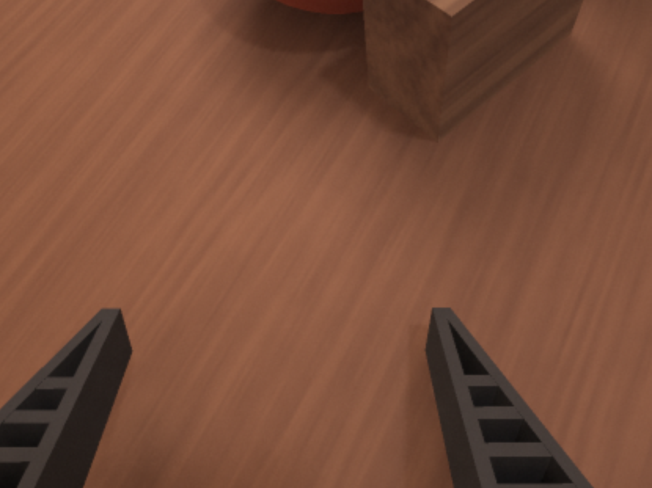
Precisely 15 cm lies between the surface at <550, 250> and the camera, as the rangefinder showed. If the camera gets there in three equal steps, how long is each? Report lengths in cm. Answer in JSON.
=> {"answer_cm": 5}
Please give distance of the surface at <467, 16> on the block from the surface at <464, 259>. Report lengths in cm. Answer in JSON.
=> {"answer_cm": 6.5}
